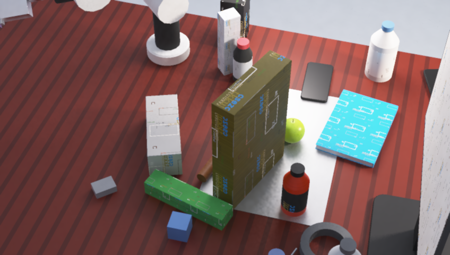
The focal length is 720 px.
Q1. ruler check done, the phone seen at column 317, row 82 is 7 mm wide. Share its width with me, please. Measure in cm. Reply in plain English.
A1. That 7 mm doesn't fit this picture. I'd estimate 7 cm.

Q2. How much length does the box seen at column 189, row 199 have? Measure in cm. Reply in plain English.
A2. around 20 cm

